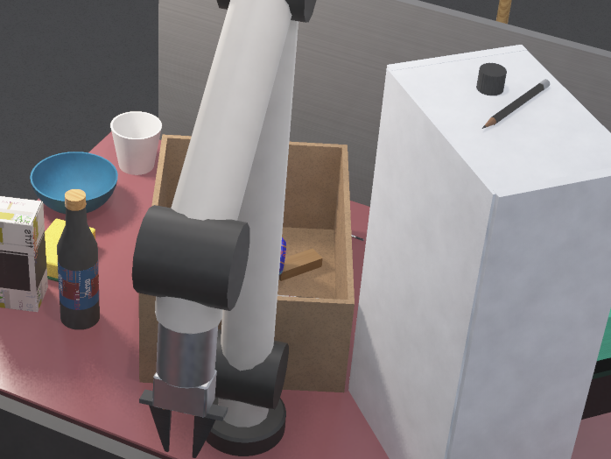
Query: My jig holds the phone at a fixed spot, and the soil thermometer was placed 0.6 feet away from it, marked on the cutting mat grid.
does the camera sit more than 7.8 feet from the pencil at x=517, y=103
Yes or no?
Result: no
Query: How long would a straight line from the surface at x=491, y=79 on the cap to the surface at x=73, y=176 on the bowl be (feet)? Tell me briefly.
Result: 3.2 feet or so.
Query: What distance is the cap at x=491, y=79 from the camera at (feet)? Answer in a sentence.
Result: I'd estimate 5.4 feet.
